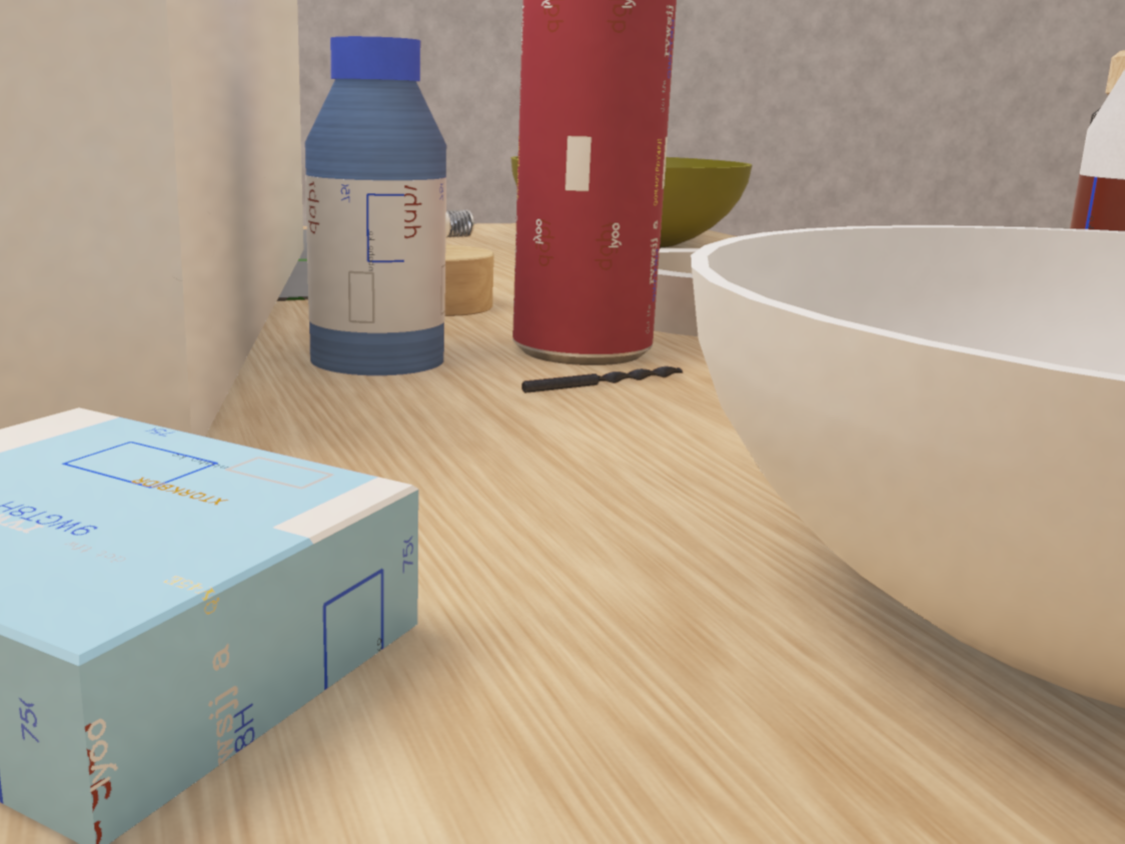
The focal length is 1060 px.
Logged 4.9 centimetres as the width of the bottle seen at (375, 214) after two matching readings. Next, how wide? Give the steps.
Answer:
Real size = 4.9 cm (your figure)
So the width is 4.9 cm.
